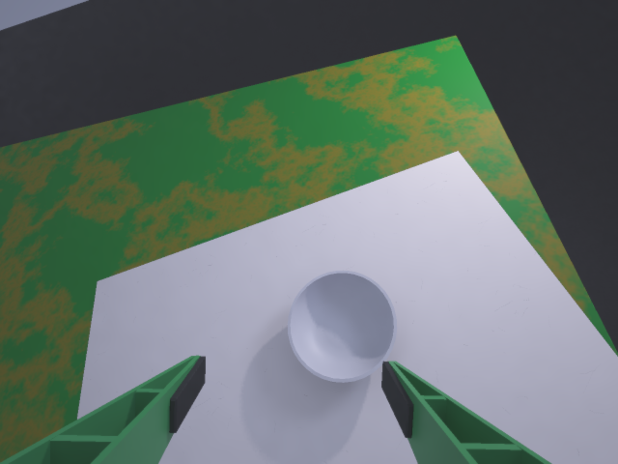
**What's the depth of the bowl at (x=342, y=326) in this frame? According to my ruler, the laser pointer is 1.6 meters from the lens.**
0.325 meters

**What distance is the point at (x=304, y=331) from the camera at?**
0.324 meters

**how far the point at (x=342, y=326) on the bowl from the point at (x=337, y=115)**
0.341 meters

